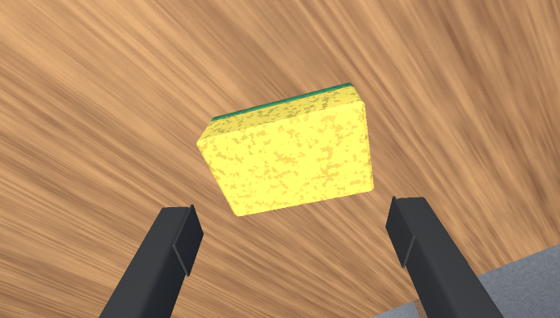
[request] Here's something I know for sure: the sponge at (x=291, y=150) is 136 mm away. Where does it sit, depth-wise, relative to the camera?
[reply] 136 mm
